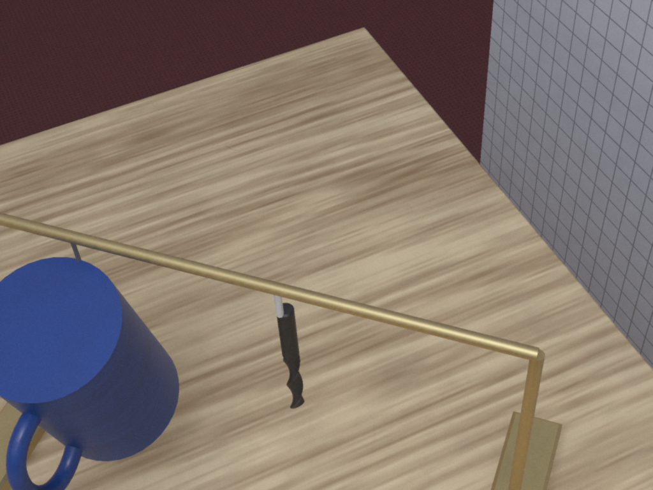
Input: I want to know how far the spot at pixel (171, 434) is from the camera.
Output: Maybe 637 millimetres.
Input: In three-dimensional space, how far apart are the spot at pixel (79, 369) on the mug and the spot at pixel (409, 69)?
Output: About 1951 millimetres apart.
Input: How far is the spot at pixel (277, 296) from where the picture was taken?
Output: That's 478 millimetres.
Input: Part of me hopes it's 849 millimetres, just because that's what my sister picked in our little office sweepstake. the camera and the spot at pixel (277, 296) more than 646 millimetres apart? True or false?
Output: false
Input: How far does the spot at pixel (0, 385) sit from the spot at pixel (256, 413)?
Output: 192 millimetres or so.
